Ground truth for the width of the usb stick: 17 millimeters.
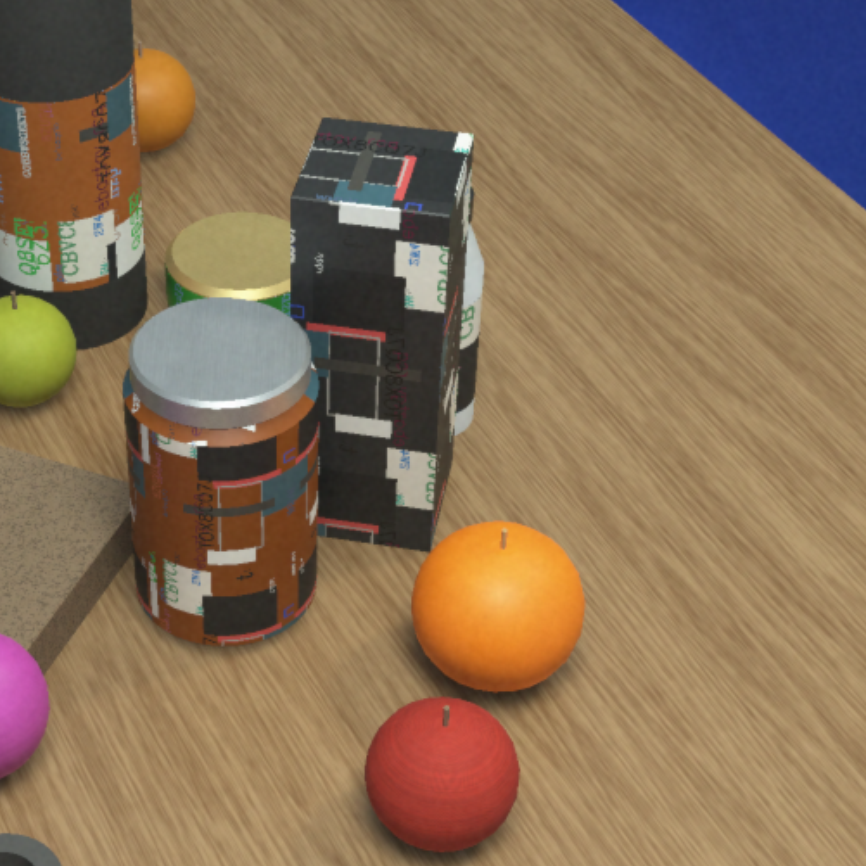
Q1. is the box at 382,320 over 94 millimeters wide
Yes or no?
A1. No

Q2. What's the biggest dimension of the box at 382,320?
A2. 205 millimeters

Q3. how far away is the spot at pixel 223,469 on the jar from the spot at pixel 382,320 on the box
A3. 105 millimeters

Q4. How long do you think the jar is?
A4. 160 millimeters

